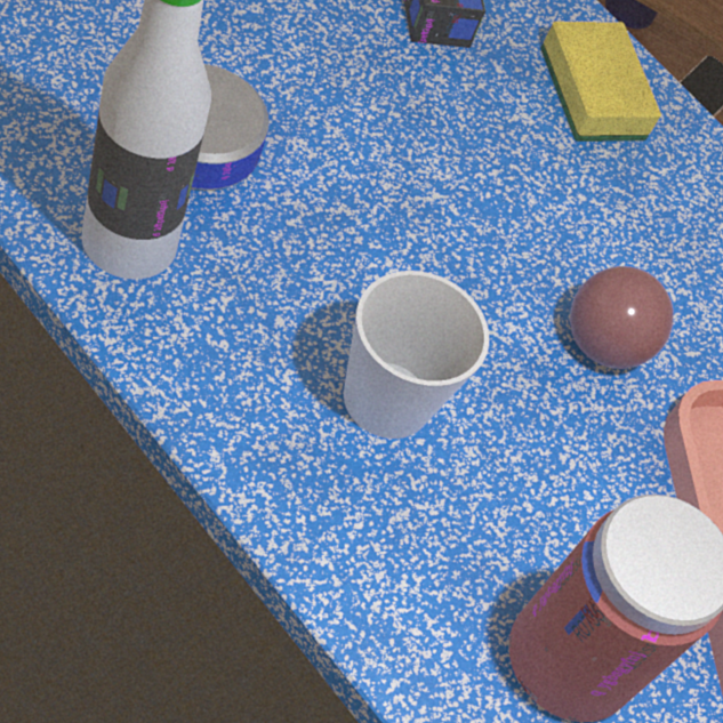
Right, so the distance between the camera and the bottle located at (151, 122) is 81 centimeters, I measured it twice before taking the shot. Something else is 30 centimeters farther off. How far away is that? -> 111 centimeters
